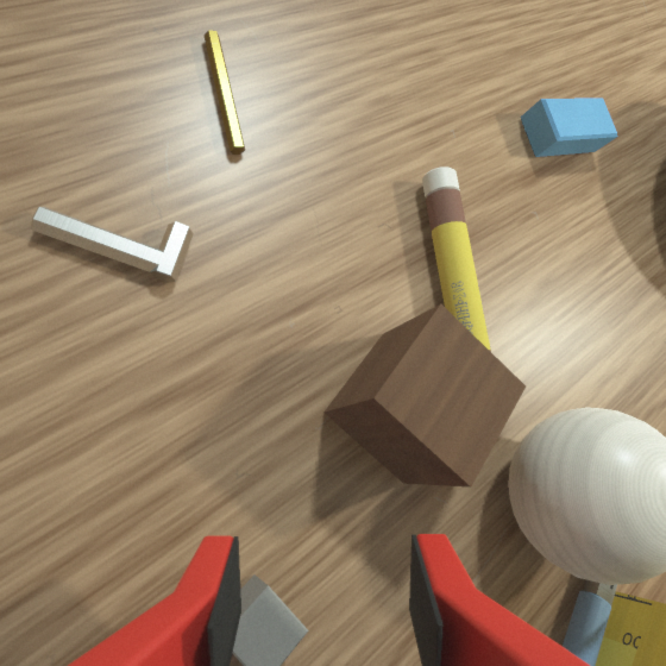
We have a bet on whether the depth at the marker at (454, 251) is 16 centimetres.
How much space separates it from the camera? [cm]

19.4 centimetres

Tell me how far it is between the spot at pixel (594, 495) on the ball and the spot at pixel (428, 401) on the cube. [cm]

5.7 centimetres

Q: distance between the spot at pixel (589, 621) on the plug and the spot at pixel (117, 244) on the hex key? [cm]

20.6 centimetres

